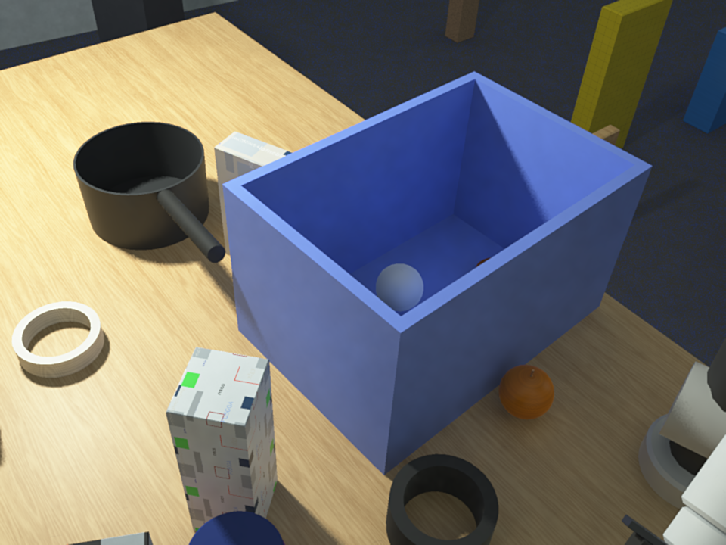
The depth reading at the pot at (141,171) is 1101 mm.
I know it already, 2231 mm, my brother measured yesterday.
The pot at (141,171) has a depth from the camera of 2231 mm.
